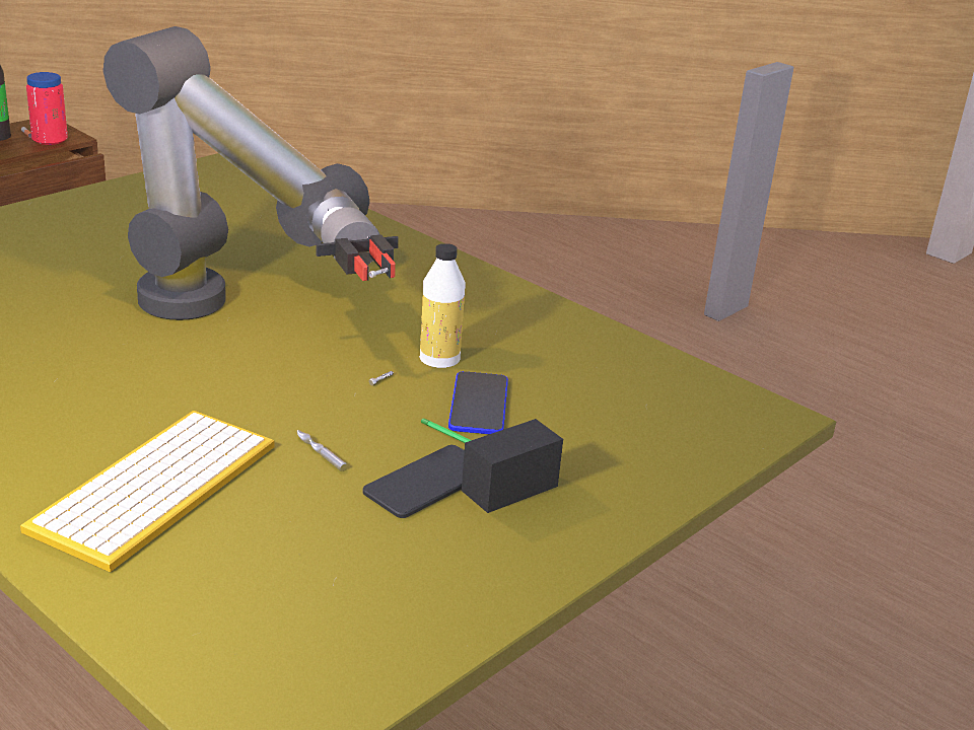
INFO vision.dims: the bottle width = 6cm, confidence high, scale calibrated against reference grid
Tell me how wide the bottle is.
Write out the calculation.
Real size = 6.0 cm (from the question)
There's nothing to calculate: the width is 6.0 cm.
